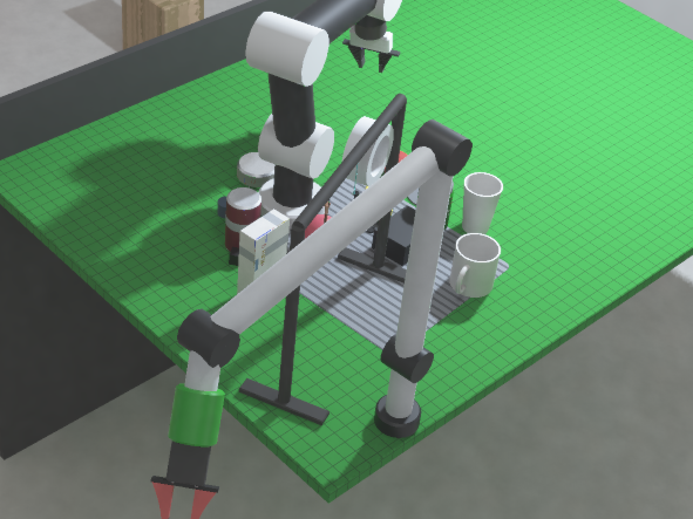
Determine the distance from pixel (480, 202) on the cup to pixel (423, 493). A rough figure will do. 3 feet
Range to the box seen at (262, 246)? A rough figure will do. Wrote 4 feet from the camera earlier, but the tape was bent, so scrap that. 8 feet
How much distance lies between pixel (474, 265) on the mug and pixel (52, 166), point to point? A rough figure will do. 3 feet
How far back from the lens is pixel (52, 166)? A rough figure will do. 9 feet
